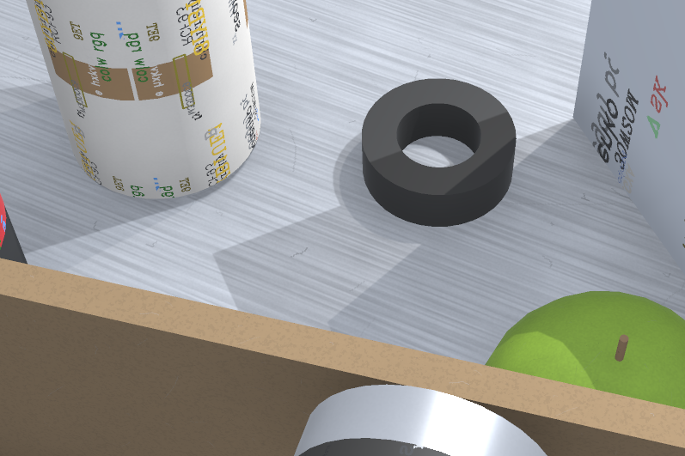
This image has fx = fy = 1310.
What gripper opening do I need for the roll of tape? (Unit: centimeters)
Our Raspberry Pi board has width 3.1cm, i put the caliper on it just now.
5.7cm.

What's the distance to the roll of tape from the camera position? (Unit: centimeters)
50.8cm.

